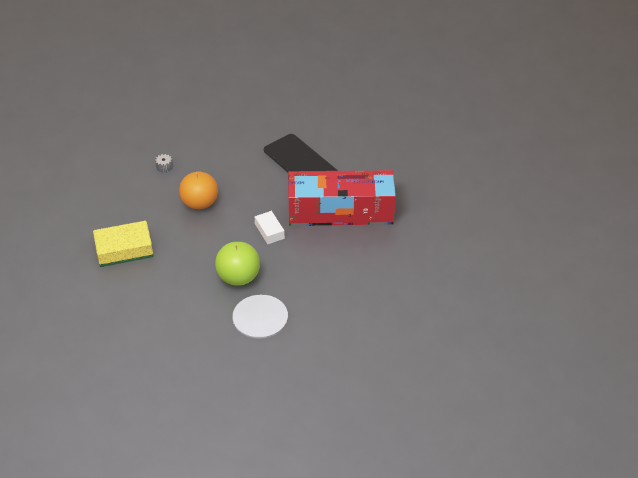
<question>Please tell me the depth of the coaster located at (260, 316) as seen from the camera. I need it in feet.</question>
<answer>5.9</answer>
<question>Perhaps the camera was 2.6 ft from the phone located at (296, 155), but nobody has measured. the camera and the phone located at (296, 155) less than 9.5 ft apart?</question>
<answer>yes</answer>
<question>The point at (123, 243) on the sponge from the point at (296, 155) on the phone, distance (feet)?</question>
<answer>1.3</answer>
